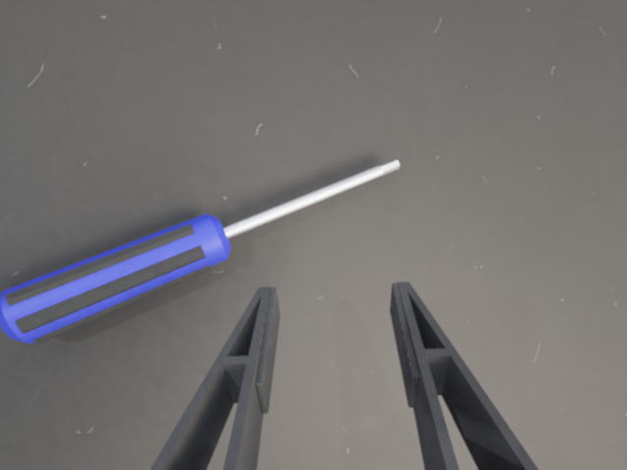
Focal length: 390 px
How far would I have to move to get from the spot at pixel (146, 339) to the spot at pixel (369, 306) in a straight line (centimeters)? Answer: Roughly 9 centimeters.
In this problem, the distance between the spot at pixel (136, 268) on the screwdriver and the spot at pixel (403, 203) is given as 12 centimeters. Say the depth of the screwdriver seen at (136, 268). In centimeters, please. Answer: Roughly 14 centimeters.
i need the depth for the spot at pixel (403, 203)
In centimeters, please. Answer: Roughly 19 centimeters.
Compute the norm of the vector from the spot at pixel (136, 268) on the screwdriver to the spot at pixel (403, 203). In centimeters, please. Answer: 12 centimeters.
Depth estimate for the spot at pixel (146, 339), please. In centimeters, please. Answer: Roughly 15 centimeters.
